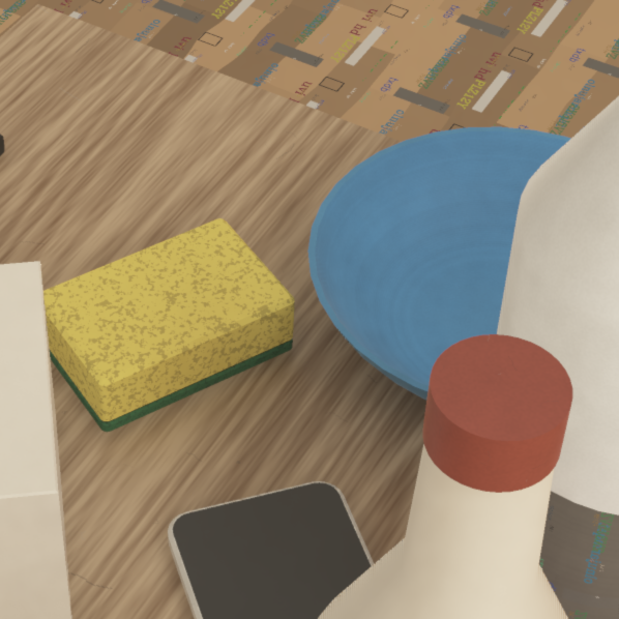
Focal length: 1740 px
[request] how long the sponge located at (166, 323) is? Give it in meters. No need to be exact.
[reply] 0.1 m.
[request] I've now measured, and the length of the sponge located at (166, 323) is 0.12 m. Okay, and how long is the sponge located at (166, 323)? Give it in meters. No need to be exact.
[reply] 0.12 m.
